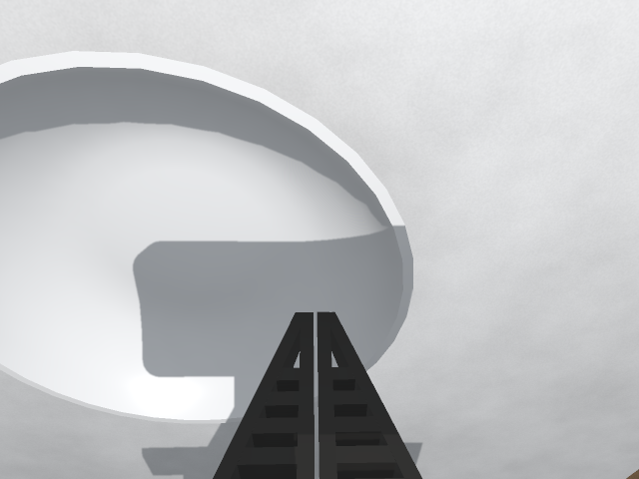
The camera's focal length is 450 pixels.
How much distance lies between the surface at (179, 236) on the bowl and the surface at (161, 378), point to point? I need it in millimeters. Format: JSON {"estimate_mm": 65}
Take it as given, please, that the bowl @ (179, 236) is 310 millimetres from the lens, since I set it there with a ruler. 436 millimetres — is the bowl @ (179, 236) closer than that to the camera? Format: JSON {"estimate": true}
